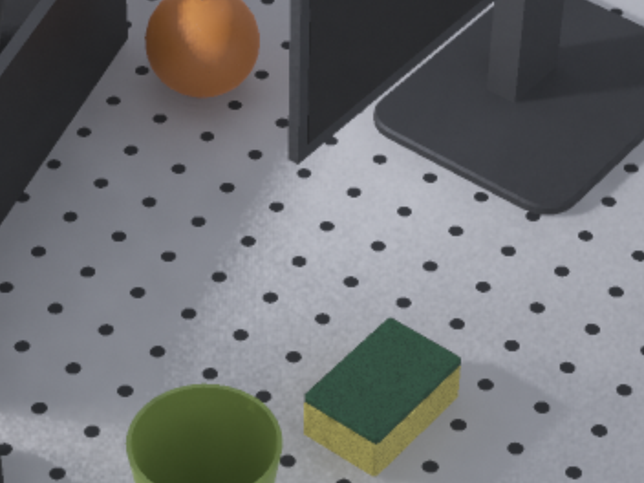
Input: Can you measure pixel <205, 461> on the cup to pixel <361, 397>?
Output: approx 0.11 m
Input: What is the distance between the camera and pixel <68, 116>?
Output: I'd say 1.71 m.
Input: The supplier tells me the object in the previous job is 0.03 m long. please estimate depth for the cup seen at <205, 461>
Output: Approximately 1.44 m.
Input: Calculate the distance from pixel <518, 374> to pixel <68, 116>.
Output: I get 0.39 m.
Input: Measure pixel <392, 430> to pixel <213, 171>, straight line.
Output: ~0.3 m
